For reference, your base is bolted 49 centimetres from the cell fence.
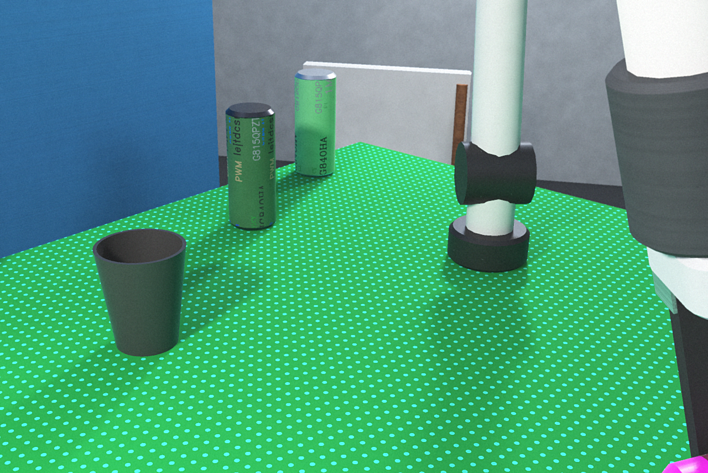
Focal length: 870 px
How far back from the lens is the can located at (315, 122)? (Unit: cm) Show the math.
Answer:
Physical span ≈ 5.2 cm
Endpoints: (295, 123), (335, 123)
Apparent span = 335 - 295 = 40 px
Depth = focal length * physical span / apparent span = 870 * 5.2 / 40 = 113.1 cm
